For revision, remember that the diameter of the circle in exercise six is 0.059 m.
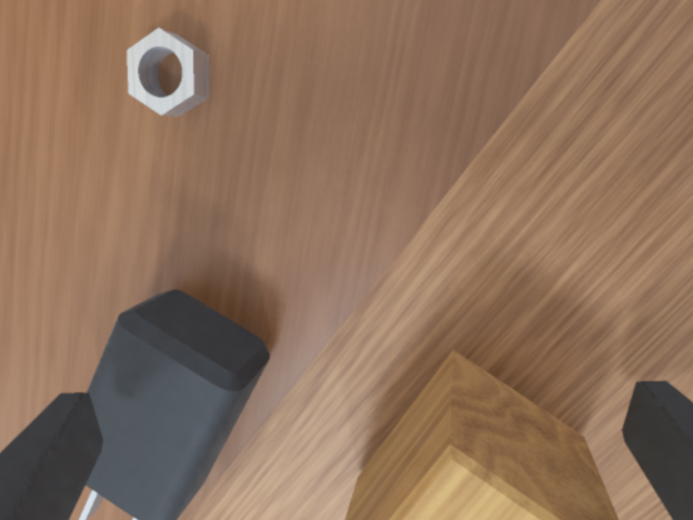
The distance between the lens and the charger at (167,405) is 0.116 m.
